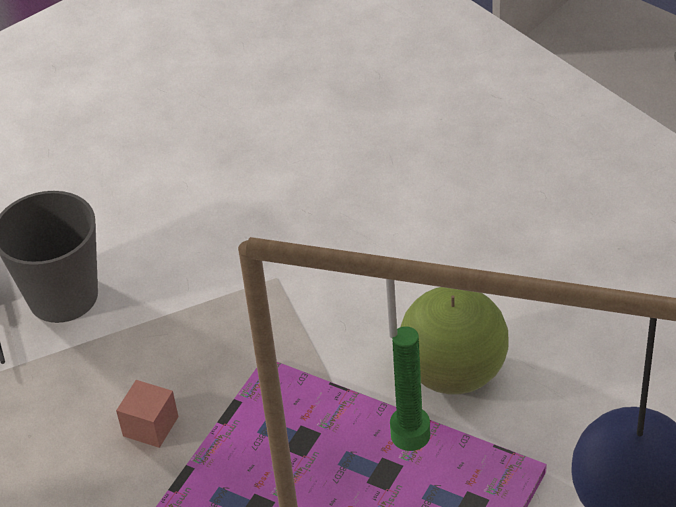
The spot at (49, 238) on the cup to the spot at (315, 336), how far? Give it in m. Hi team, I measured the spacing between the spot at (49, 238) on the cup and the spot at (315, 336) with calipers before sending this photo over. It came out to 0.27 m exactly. The spot at (49, 238) on the cup and the spot at (315, 336) are 0.27 m apart.
